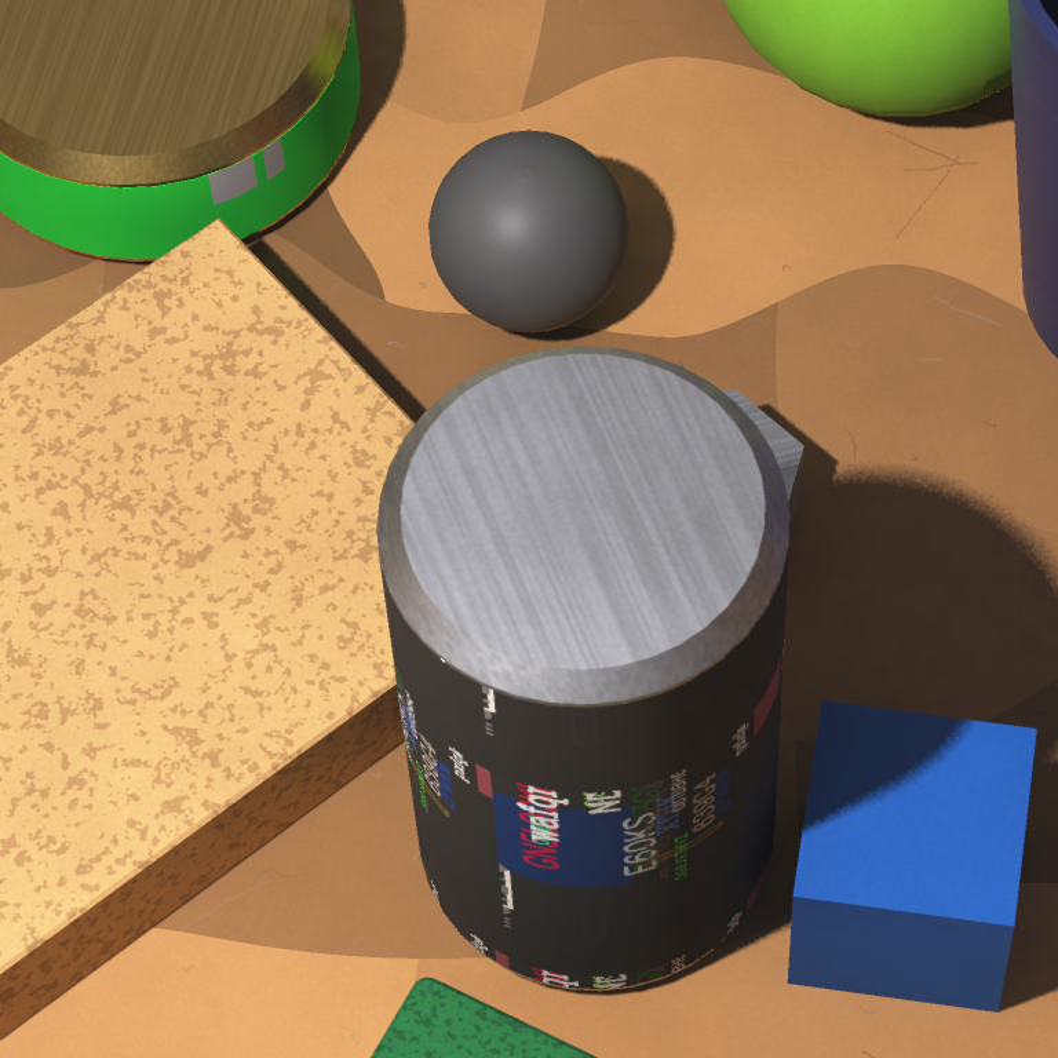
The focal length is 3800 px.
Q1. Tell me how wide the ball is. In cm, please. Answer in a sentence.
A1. It measures about 4 cm.

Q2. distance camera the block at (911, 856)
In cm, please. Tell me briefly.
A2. 67 cm, roughly.

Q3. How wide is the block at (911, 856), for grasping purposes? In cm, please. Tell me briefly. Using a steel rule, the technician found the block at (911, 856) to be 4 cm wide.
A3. 4 cm

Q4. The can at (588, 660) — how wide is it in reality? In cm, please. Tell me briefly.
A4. 7 cm

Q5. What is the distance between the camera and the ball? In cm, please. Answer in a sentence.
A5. The depth is 76 cm.

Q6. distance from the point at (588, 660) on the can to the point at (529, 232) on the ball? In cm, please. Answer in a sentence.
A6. I get 17 cm.

